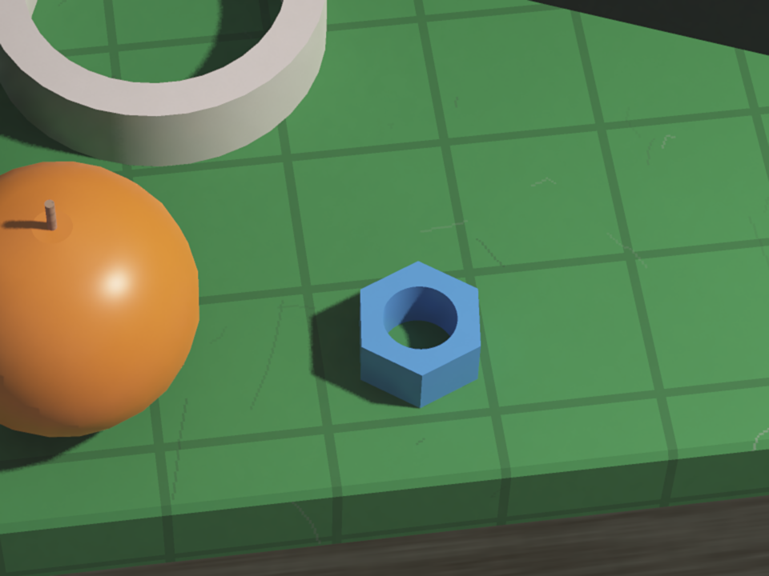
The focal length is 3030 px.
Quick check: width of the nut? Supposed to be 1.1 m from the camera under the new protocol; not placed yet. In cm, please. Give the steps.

Distance ≈ 81.7 cm
Opposite edges: (360, 334), (479, 334)
Size in pixels = 479 − 360 = 119 px
Physical size = distance × size in pixels ÷ focal length = 81.7 × 119 ÷ 3030 = 3.2 cm
